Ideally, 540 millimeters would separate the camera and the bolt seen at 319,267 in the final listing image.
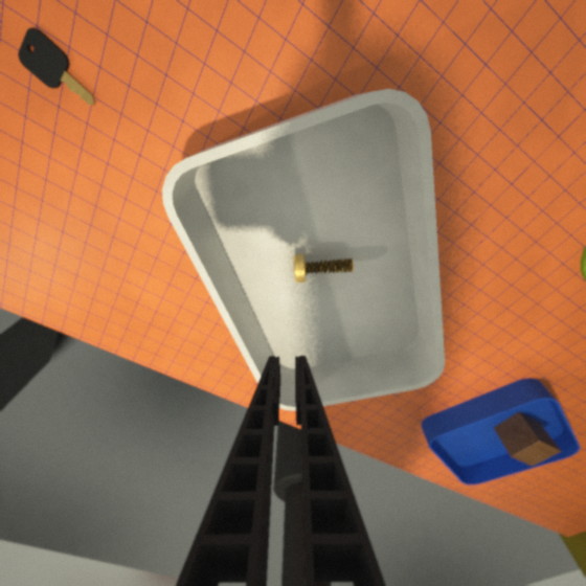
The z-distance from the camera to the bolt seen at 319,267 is 236 millimeters.
